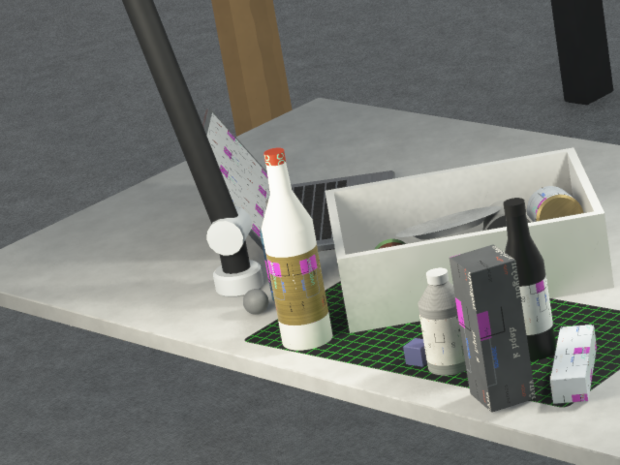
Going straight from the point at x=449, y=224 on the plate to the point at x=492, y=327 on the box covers 0.6 m.
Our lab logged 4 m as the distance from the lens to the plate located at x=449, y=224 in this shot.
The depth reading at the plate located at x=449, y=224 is 4 m.
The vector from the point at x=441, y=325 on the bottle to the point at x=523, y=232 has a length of 0.2 m.
